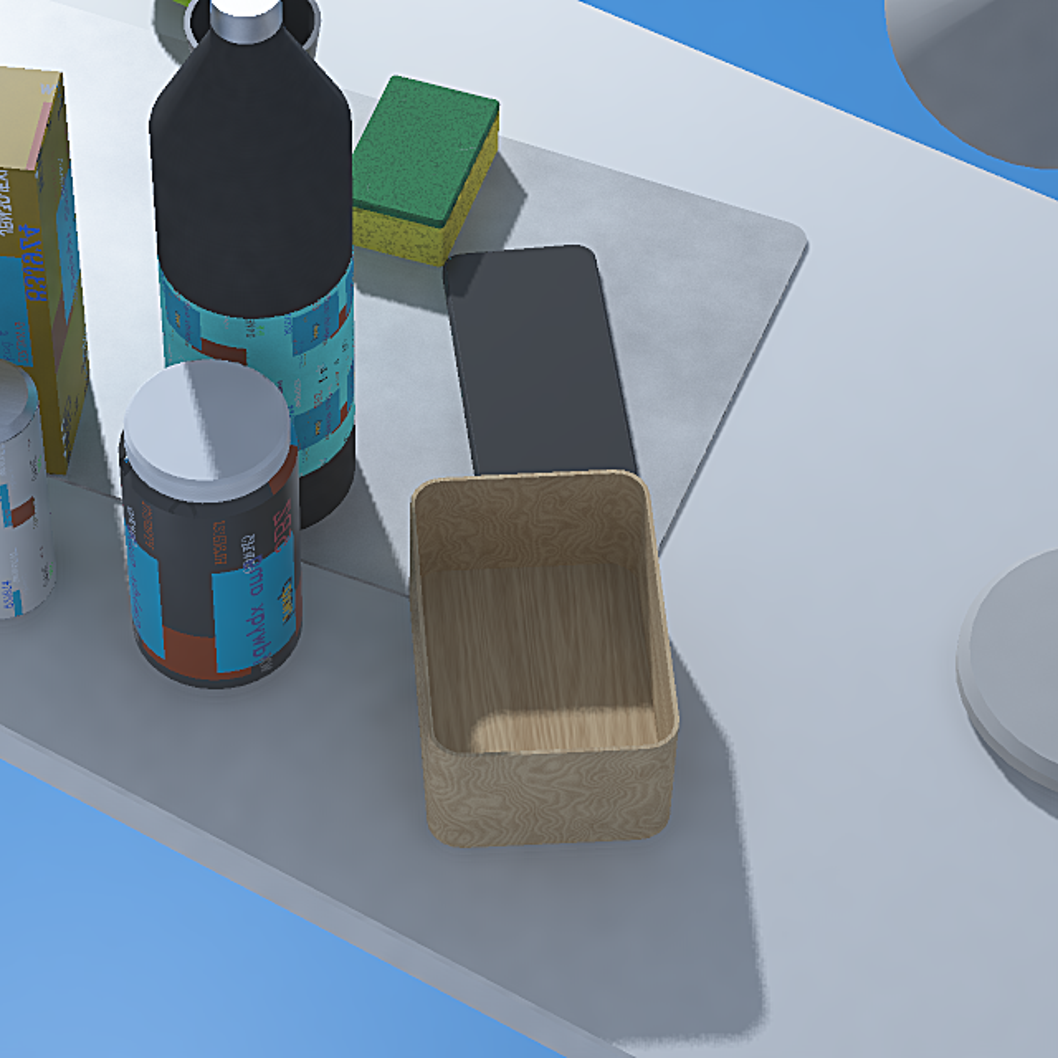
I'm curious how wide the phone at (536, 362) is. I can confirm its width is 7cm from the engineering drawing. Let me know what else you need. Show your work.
Physical span ≈ 7.0 cm (as stated)
So the width is 7.0 cm.
